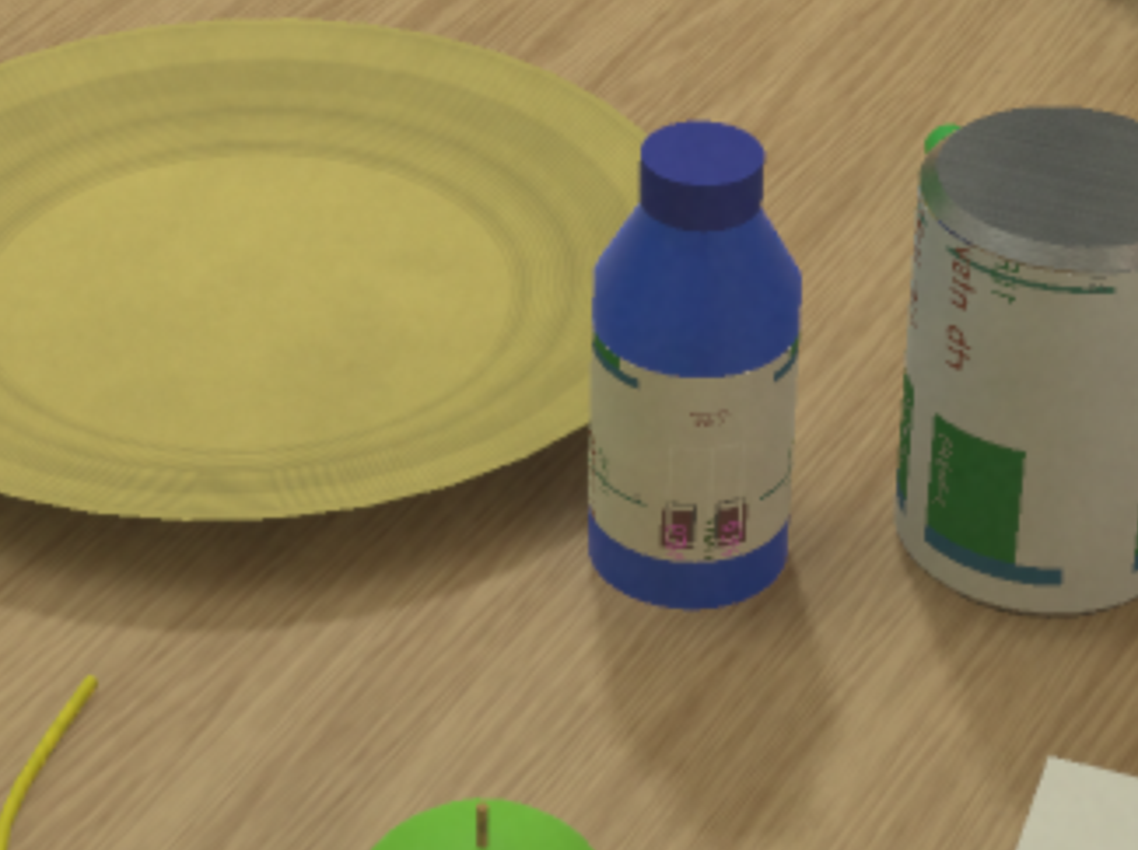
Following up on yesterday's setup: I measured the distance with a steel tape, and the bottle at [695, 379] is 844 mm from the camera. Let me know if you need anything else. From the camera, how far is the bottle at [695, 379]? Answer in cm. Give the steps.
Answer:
Distance ≈ 84.4 cm (from the question)
There's nothing to calculate: the depth is 84.4 cm.
